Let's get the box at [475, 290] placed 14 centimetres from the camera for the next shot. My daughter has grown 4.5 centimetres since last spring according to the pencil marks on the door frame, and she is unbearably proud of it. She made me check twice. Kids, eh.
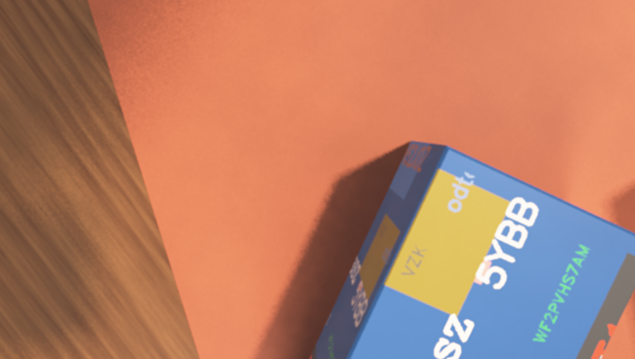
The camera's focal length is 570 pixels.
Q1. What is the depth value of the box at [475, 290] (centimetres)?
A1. The box at [475, 290] sits 14.5 cm from the camera.

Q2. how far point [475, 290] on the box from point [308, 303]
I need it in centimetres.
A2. Going straight from point [475, 290] on the box to point [308, 303] covers 7.4 cm.

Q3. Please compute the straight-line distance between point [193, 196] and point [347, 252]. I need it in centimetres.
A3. The vector from point [193, 196] to point [347, 252] has a length of 5.7 cm.

